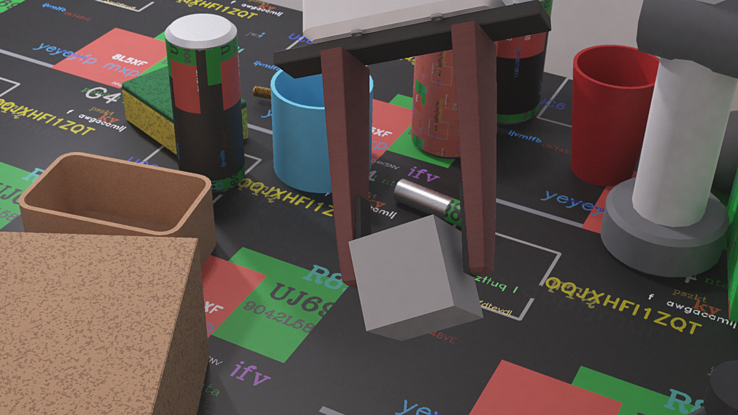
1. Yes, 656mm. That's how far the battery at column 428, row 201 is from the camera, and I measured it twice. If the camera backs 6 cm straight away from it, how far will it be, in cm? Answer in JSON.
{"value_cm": 71.6}
